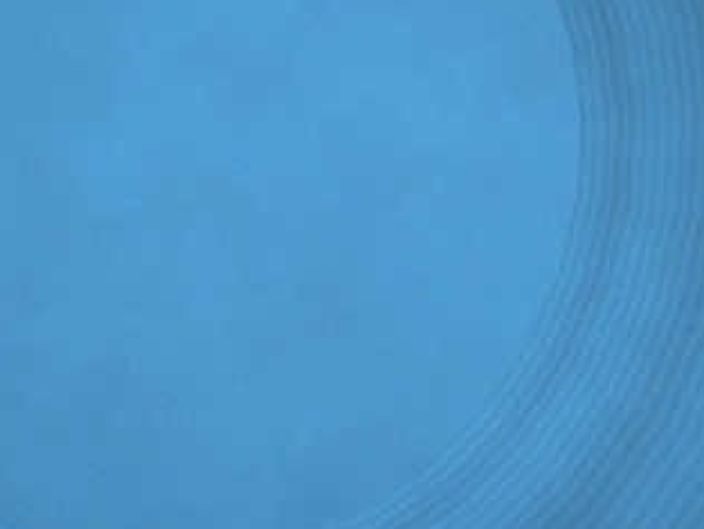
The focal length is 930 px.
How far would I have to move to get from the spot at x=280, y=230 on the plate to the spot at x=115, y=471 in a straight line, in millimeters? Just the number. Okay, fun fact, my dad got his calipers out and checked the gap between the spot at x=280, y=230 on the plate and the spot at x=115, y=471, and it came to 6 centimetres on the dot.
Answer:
60
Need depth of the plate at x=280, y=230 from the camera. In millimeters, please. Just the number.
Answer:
191
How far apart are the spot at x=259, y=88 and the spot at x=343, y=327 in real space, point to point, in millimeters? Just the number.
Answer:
53
